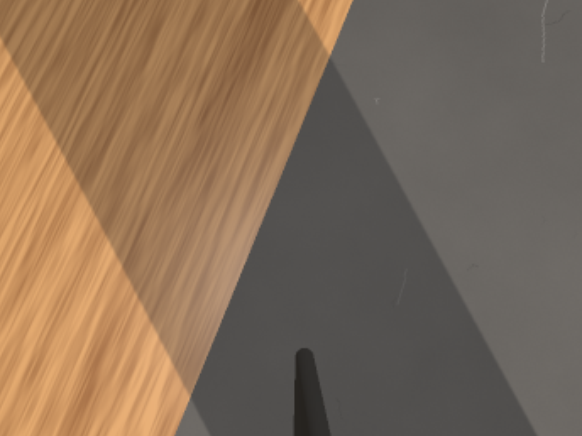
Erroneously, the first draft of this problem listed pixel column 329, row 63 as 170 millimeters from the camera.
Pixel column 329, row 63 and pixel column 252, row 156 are 46 millimeters apart.
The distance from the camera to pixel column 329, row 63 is 249 millimeters.
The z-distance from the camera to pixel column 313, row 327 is 230 millimeters.
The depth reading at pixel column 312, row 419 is 104 millimeters.
